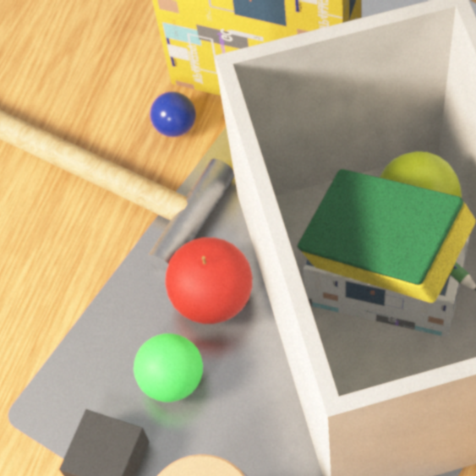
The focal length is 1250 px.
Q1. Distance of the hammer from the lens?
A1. About 113.1 centimeters from the camera.

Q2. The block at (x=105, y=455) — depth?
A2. Approximately 100.2 centimeters.

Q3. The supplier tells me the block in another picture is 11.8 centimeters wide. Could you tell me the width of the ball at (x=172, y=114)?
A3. 4.2 centimeters or so.

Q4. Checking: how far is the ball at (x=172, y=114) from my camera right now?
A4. Looks like 114.4 centimeters.

